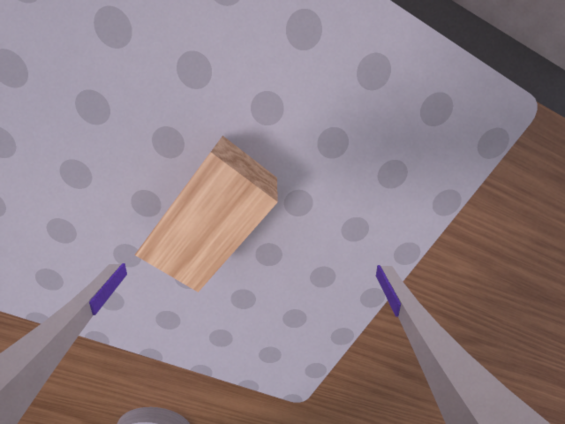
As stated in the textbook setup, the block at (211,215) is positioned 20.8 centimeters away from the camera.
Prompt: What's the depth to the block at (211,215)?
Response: 20.8 centimeters

